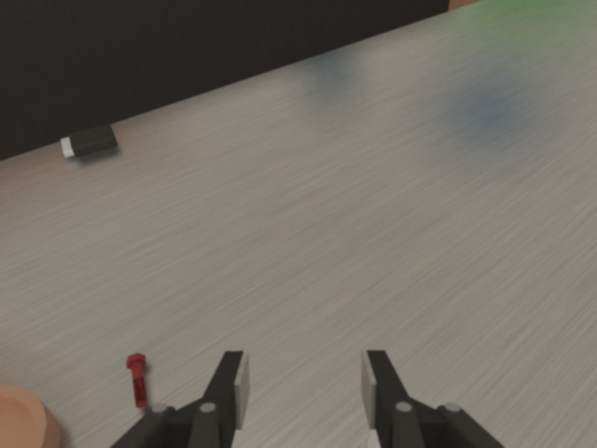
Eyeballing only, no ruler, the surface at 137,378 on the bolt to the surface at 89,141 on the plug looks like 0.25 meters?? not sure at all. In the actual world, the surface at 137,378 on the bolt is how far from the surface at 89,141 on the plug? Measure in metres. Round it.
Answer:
0.27 meters
